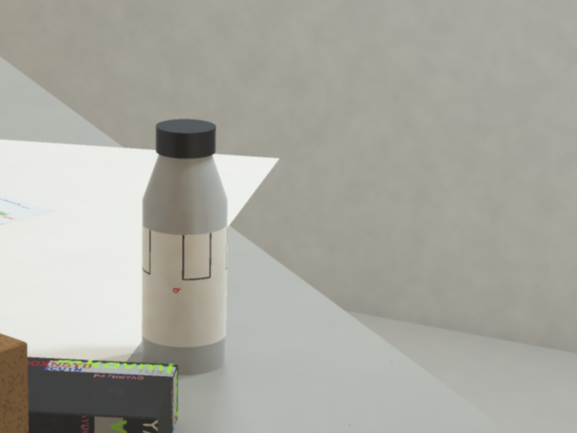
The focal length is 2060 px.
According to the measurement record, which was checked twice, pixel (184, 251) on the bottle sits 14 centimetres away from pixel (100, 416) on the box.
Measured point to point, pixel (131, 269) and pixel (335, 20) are 268 centimetres apart.
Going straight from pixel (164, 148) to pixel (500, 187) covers 279 centimetres.
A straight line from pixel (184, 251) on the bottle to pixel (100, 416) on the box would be 14 centimetres long.
